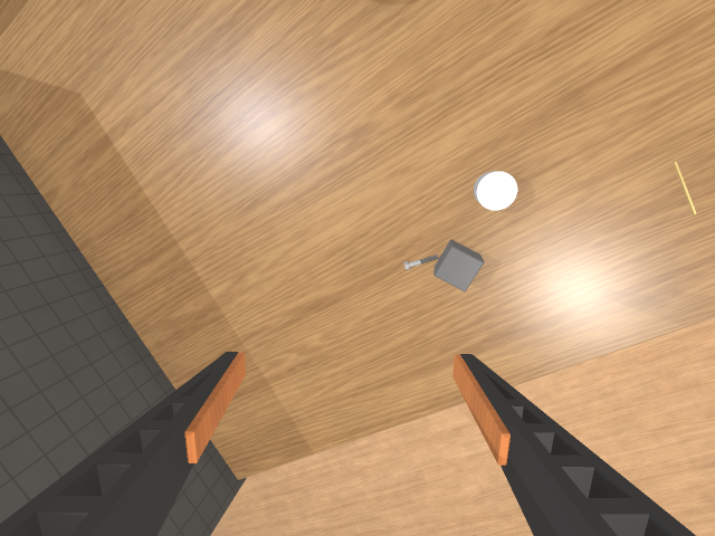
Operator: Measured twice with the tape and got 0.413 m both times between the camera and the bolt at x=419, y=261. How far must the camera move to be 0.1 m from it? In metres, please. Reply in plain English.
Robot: That would be 0.313 m.
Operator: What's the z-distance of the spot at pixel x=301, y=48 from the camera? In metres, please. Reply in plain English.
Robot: The depth of the spot at pixel x=301, y=48 is 0.387 m.
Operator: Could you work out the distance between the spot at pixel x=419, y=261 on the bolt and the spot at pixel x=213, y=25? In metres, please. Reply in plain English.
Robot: The direct distance between the spot at pixel x=419, y=261 on the bolt and the spot at pixel x=213, y=25 works out to 0.359 m.
